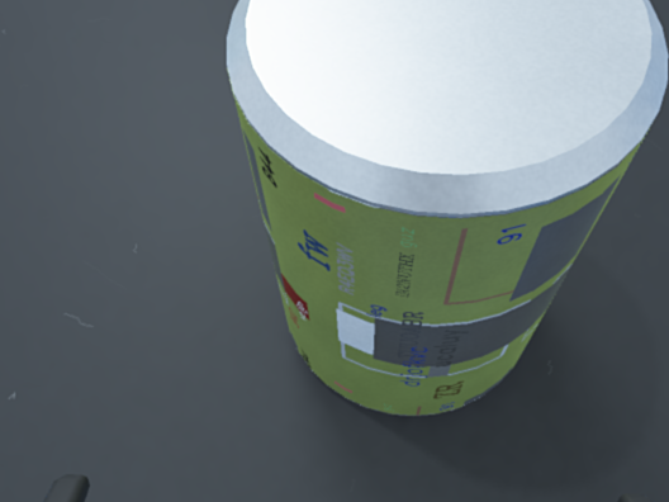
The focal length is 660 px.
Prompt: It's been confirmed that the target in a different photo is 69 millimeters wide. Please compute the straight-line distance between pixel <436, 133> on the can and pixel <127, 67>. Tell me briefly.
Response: 196 millimeters or so.

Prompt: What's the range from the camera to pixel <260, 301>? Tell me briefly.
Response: Around 206 millimeters.

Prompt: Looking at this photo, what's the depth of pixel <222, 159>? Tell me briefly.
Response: Roughly 234 millimeters from the viewpoint.

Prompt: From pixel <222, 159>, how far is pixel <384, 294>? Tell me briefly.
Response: Somewhere around 130 millimeters.

